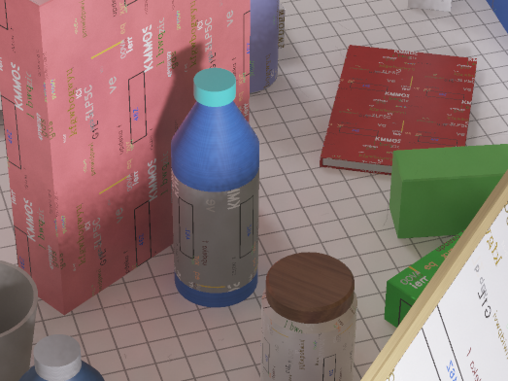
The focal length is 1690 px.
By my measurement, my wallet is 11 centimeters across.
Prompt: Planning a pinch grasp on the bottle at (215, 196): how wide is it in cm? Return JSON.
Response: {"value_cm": 6.4}

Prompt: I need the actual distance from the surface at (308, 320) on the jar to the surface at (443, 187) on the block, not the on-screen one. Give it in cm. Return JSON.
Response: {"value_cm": 23}

